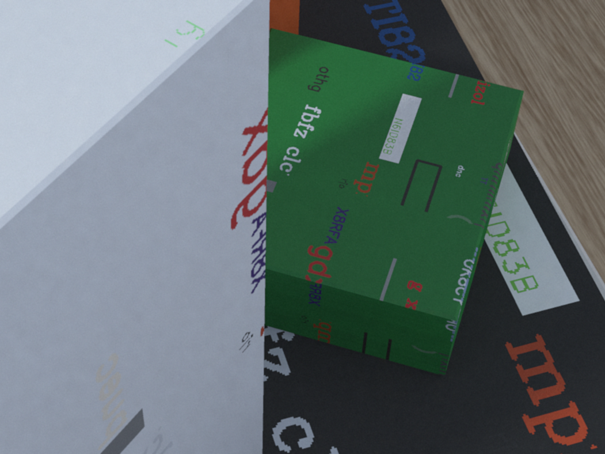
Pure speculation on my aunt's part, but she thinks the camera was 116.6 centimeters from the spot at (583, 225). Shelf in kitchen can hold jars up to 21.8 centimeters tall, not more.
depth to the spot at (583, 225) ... 145.3 centimeters
